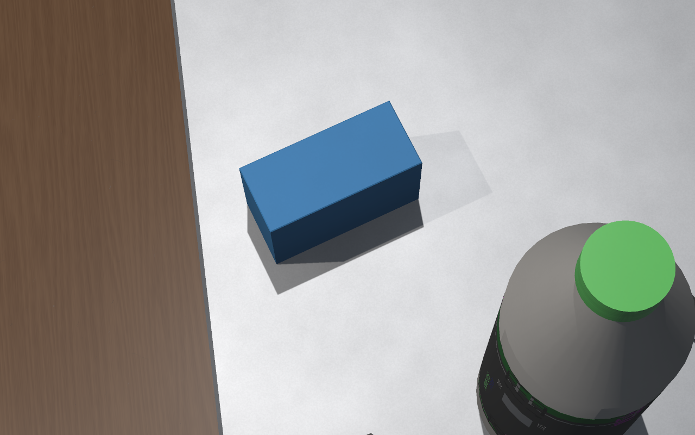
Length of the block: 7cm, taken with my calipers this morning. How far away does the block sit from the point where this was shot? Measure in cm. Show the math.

Real span ≈ 7.0 cm (from the question)
Endpoints: (254, 217), (412, 144)
Span in the image = √((412 − 254)² + (217 − 144)²) = 174 px
Focal length ≈ 1510 px
Distance from the camera = focal length × real span / span in the image = 1510 × 7.0 / 174 = 60.7 cm
